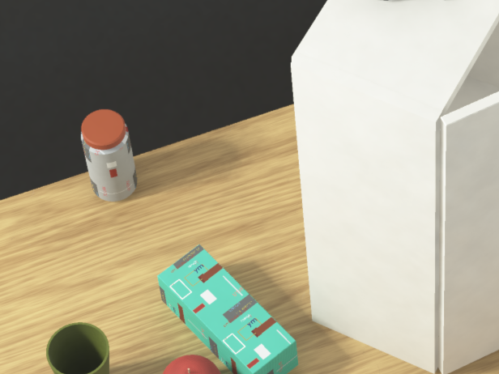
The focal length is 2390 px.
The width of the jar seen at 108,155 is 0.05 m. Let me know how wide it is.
0.05 m
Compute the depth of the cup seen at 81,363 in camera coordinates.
2.53 m
